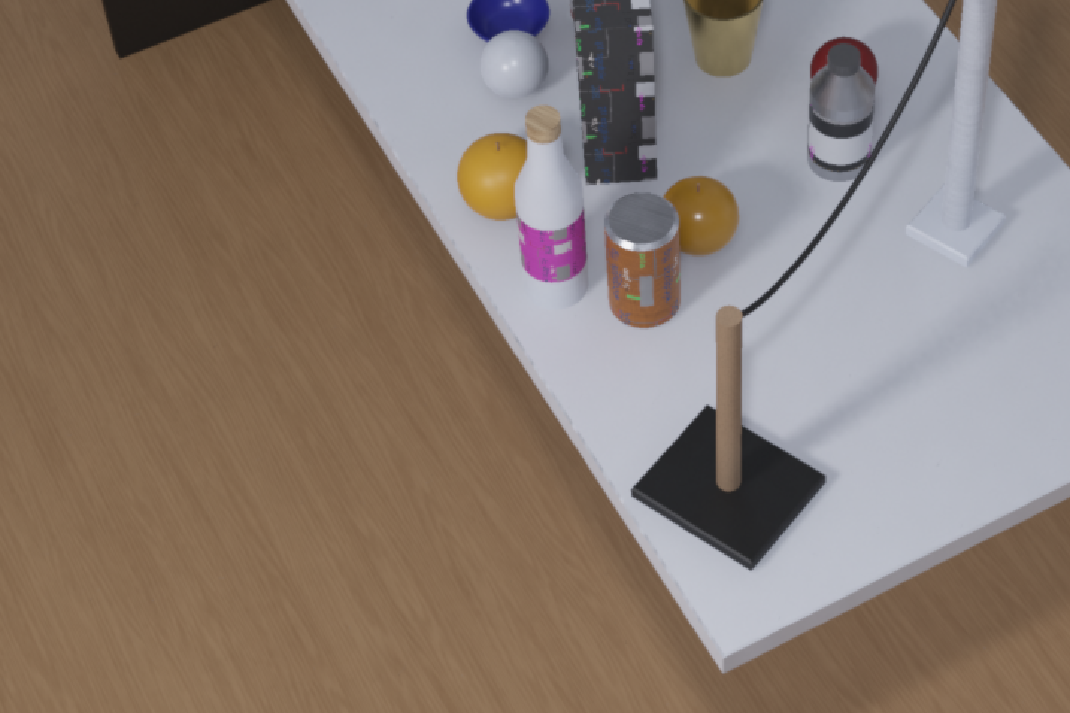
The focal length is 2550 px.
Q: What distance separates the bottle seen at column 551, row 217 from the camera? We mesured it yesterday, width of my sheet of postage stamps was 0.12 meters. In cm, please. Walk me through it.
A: Actual span ≈ 5.8 cm
Opposite edges: (517, 209), (583, 205)
Apparent span = √((583 − 517)² + (209 − 205)²) = 66 px
Depth = focal length × actual span ÷ apparent span = 2550 × 5.8 ÷ 66 = 224.1 cm
